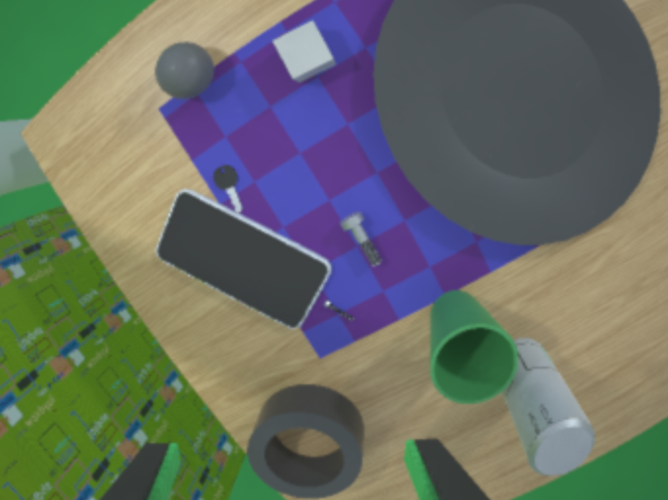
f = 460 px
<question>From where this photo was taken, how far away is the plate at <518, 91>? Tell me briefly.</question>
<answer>The depth at the plate at <518, 91> is 34 centimeters.</answer>
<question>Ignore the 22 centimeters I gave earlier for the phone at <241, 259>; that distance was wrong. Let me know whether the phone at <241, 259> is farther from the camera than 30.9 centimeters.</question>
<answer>yes</answer>
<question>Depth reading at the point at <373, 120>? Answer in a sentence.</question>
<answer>The camera sees the point at <373, 120> at a depth of 36.1 centimeters.</answer>
